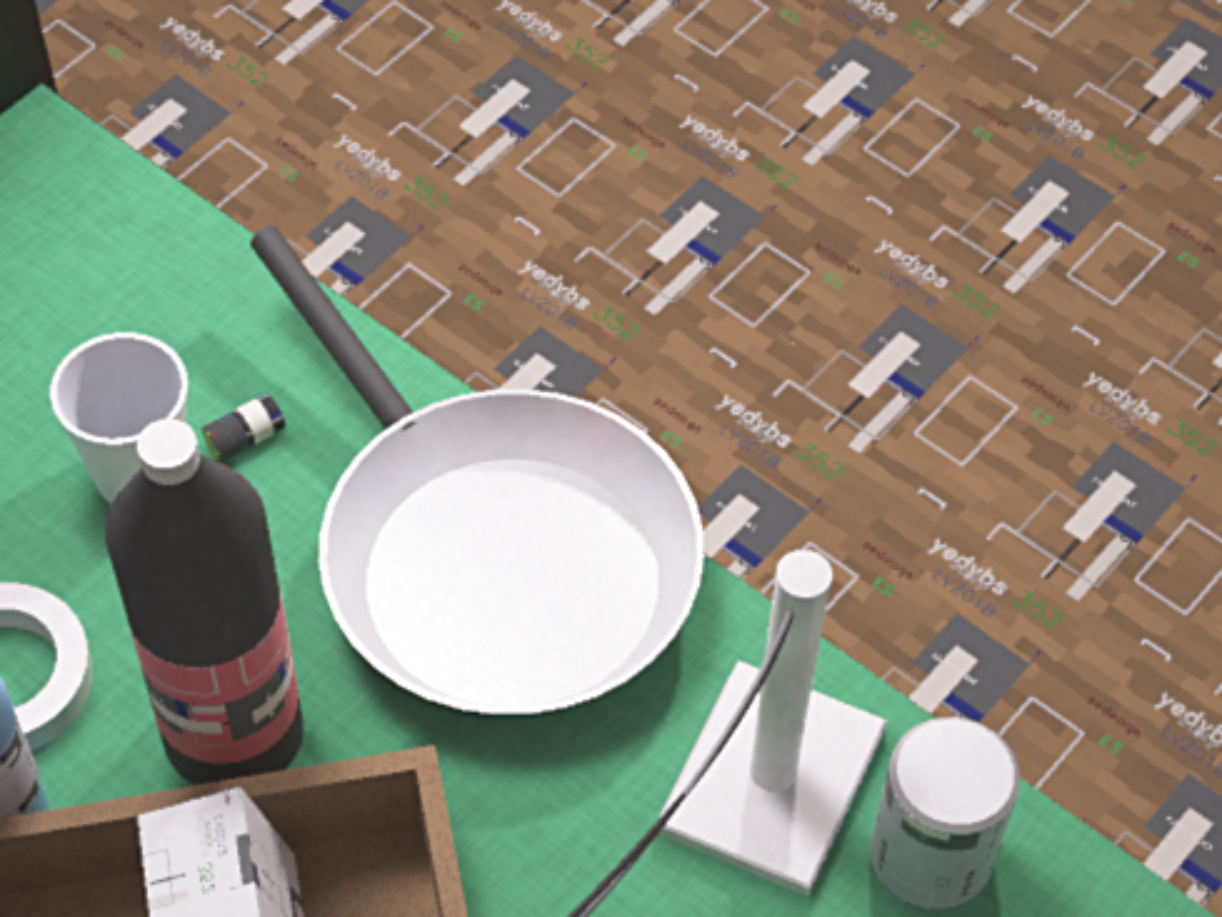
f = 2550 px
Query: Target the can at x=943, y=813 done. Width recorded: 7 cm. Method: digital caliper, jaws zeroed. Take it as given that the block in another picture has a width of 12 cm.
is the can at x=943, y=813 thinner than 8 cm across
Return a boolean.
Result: true
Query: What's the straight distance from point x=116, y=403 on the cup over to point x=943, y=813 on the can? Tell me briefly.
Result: 60 cm
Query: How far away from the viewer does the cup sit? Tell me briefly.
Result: It's 164 cm away.
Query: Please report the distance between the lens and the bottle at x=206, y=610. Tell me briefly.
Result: It's 136 cm away.
